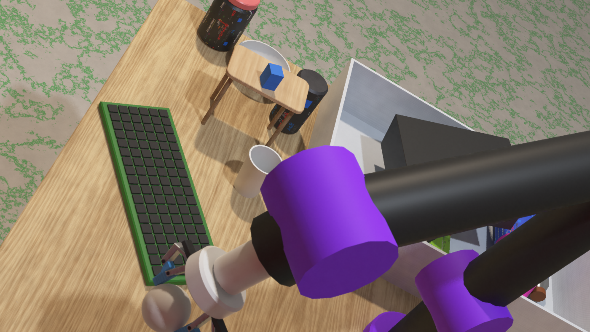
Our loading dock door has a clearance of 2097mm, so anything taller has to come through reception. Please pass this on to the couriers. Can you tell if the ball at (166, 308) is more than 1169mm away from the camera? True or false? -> false
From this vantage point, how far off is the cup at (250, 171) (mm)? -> 1452
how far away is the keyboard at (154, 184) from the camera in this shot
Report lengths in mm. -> 1388
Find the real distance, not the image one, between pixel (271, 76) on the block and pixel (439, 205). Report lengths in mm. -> 639
